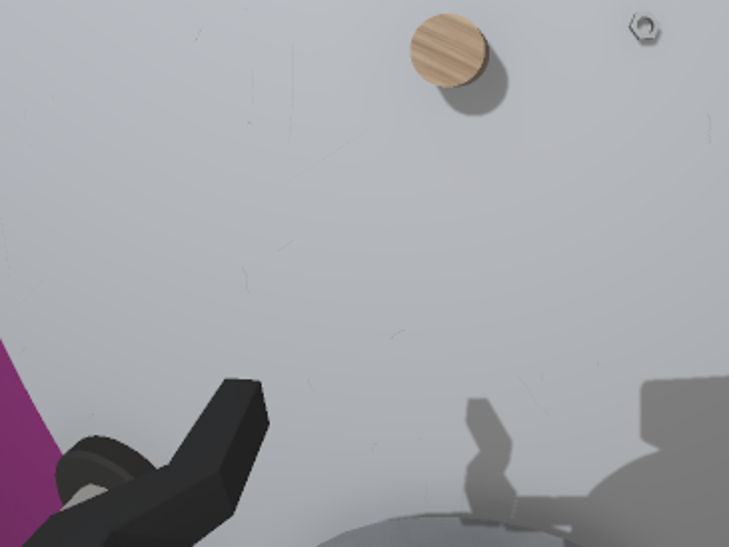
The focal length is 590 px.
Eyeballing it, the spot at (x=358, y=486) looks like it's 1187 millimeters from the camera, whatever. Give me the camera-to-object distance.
280 millimeters
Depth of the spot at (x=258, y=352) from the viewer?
269 millimeters
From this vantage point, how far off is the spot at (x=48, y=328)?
307 millimeters
